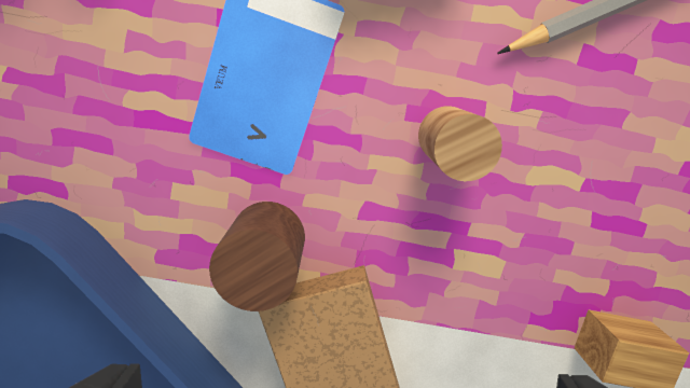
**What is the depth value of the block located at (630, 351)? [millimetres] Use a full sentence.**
The z-distance from the camera to the block located at (630, 351) is 239 mm.

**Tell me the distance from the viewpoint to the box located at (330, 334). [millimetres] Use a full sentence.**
Along the camera's viewing axis, the box located at (330, 334) is 247 mm out.

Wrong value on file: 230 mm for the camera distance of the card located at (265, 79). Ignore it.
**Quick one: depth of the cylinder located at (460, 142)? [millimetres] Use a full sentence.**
The distance from the camera to the cylinder located at (460, 142) is 200 mm.

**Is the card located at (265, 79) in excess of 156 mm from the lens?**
yes

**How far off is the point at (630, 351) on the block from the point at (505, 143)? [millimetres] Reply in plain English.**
Straight-line distance, the point at (630, 351) on the block to the point at (505, 143): 120 mm.

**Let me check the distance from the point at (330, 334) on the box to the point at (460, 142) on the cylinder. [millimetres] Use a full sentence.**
Taking depth into account, the point at (330, 334) on the box and the point at (460, 142) on the cylinder are 119 mm apart.

